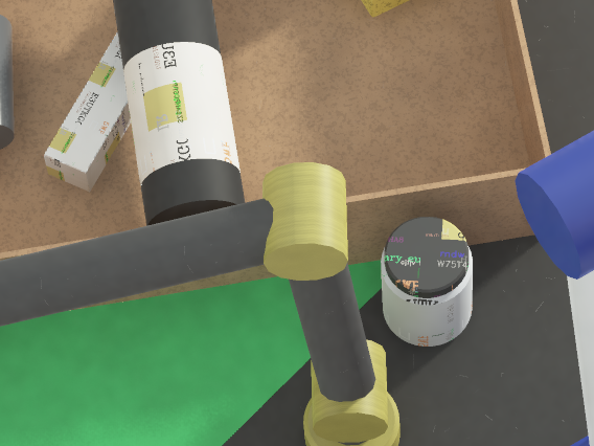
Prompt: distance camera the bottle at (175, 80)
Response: 2.82 m from the camera.

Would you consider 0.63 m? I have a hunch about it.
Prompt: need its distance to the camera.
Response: Roughly 2.82 m.

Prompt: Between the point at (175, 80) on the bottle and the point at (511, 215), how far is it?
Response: roughly 0.32 m

